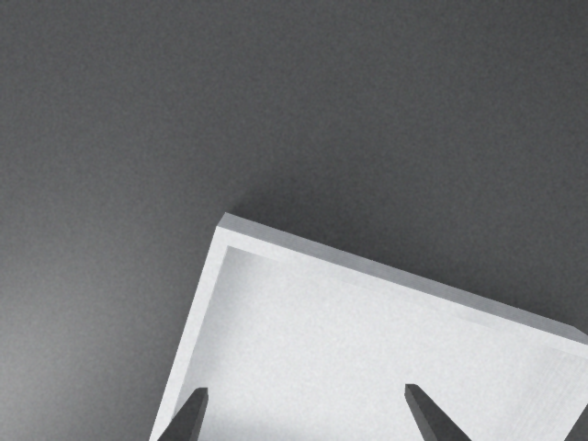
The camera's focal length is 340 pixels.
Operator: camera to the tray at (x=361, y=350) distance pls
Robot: The depth is 16 cm.
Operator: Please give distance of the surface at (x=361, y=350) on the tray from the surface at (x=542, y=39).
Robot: Straight line: 14 cm.
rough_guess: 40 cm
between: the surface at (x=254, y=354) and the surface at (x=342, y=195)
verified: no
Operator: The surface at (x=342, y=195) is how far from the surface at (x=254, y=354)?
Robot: roughly 8 cm
